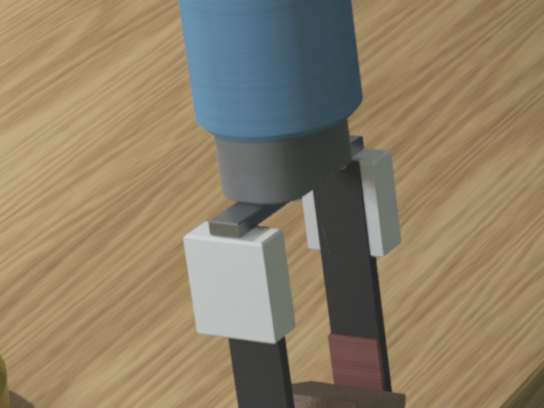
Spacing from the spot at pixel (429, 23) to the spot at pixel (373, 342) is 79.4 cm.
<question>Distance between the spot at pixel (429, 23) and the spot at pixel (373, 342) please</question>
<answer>79.4 cm</answer>
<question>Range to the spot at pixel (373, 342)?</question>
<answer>119.6 cm</answer>
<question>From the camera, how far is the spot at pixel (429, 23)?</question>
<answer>195.9 cm</answer>
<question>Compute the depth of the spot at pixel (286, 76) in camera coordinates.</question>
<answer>108.3 cm</answer>
